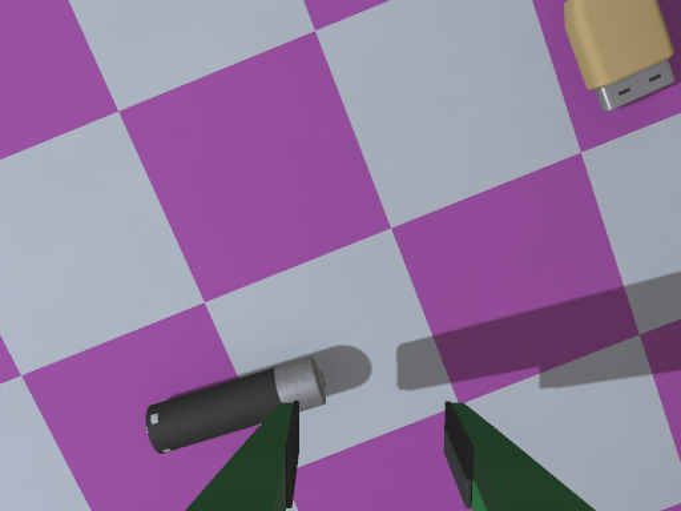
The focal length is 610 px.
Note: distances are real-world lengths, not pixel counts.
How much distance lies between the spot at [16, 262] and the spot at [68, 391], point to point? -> about 41mm
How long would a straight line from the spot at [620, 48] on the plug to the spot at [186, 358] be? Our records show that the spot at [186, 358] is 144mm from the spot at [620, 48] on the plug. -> 144mm
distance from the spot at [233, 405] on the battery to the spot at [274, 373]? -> about 14mm
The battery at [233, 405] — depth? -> about 166mm
